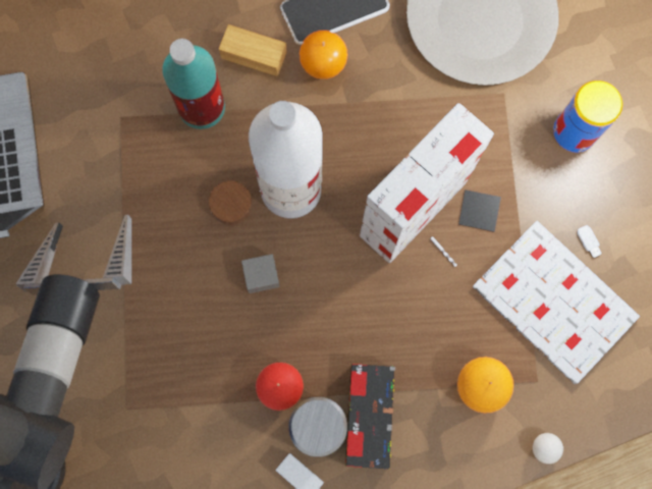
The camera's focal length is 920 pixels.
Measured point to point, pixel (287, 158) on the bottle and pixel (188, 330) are 34 centimeters apart.
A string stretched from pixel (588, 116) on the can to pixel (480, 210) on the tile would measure 20 centimeters.
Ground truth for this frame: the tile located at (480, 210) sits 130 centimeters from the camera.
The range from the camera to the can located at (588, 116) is 121 centimeters.
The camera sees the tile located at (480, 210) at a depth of 130 centimeters.
